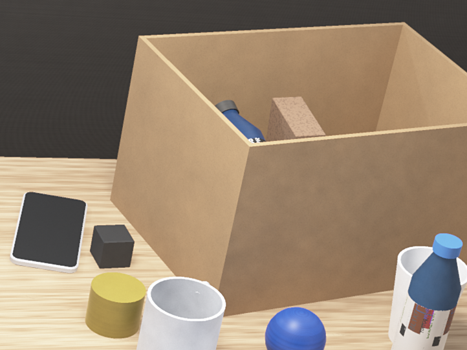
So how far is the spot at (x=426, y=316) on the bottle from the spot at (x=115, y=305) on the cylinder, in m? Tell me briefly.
Close to 0.33 m.
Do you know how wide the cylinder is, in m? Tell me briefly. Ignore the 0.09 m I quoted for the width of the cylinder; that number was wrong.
I'd estimate 0.06 m.
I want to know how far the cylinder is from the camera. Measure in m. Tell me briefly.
It's roughly 1.87 m from the lens.
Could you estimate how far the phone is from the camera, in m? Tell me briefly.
It's roughly 2.03 m from the lens.
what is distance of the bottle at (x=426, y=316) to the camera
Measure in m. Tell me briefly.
Around 1.89 m.
